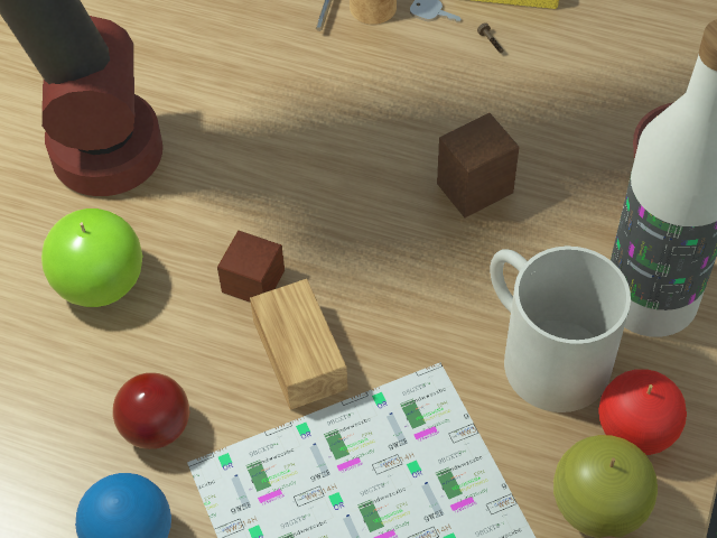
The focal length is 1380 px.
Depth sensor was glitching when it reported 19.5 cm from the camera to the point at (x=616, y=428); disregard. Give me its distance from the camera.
Around 99.6 cm.
